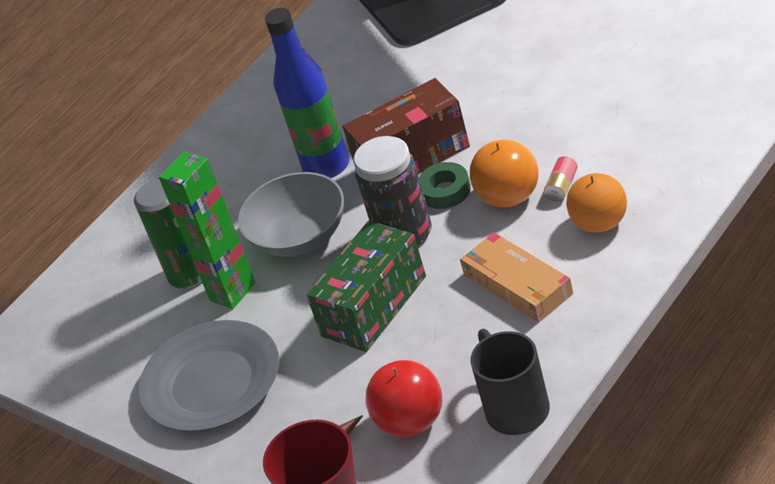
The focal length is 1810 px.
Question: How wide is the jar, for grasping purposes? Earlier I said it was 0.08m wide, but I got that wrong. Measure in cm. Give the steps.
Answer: Depth ≈ 203.5 cm
Edges: (363, 200), (420, 184)
Apparent span = √((420 − 363)² + (200 − 184)²) = 59 px
Physical span = depth × apparent span / focal length = 203.5 × 59 / 1810 = 6.6 cm
